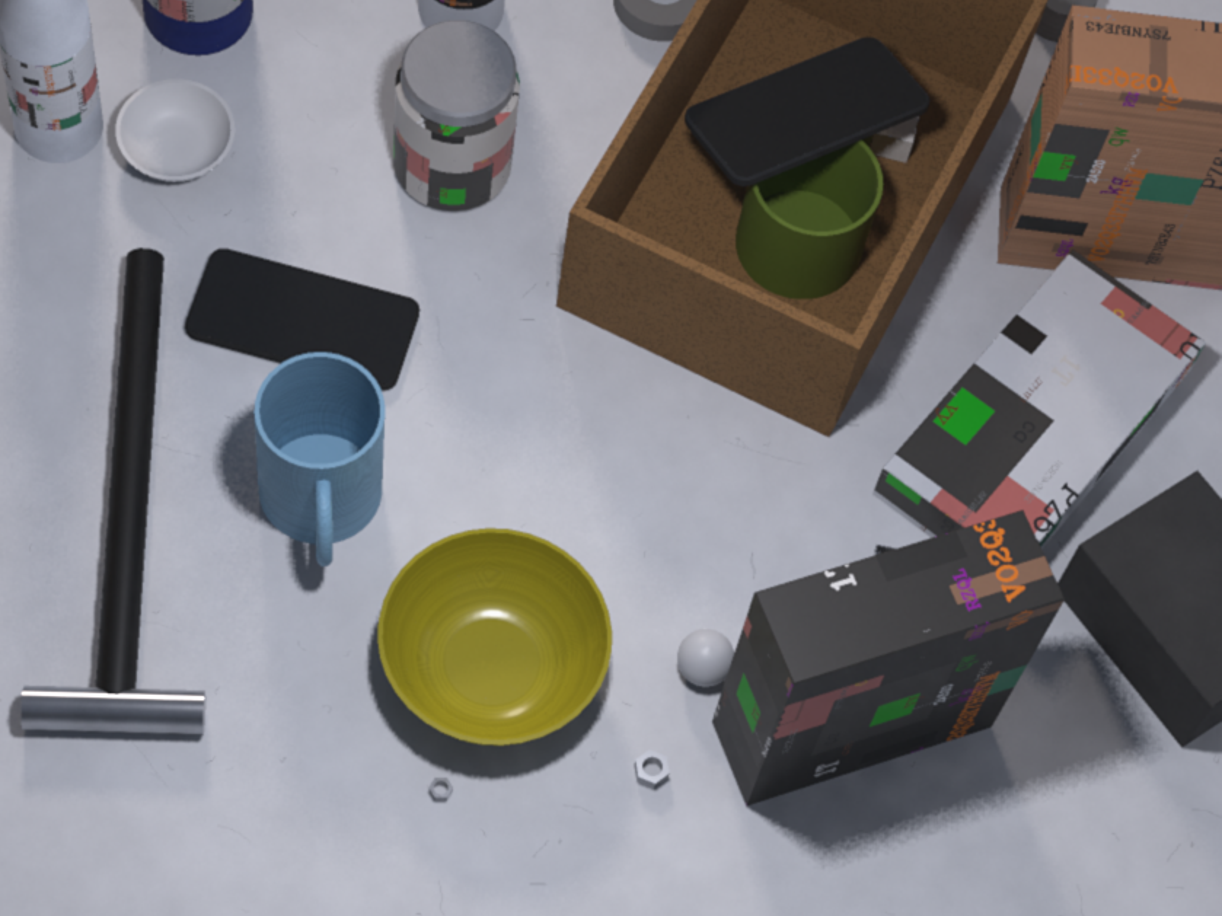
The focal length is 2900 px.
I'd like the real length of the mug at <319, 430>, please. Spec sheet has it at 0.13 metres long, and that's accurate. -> 0.13 metres.
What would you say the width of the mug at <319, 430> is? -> 0.08 metres.
